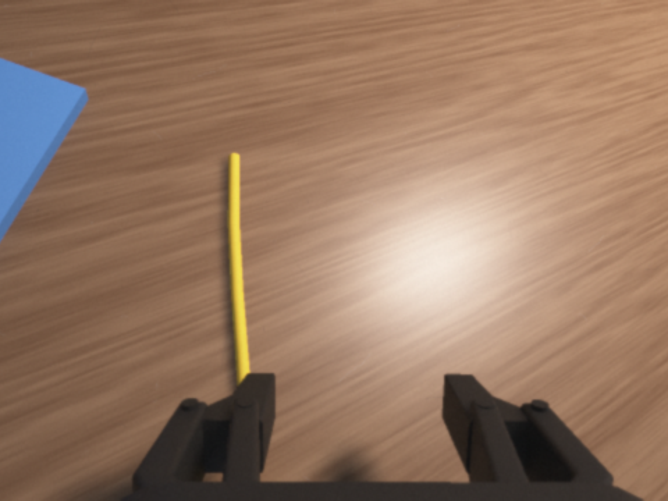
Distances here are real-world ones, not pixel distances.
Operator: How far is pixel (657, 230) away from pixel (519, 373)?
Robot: The 3D distance between pixel (657, 230) and pixel (519, 373) comes to 135 mm.
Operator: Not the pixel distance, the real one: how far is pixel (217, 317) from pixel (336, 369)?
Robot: Measured in 3D, the distance from pixel (217, 317) to pixel (336, 369) is 50 mm.
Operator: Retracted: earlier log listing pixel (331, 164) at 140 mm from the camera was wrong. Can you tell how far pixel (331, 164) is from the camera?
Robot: Relative to the camera, pixel (331, 164) sits at a depth of 222 mm.
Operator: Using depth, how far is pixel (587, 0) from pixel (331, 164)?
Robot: The segment joining pixel (587, 0) and pixel (331, 164) has a length of 260 mm.
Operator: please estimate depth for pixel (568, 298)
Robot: The distance from the camera to pixel (568, 298) is 229 mm.
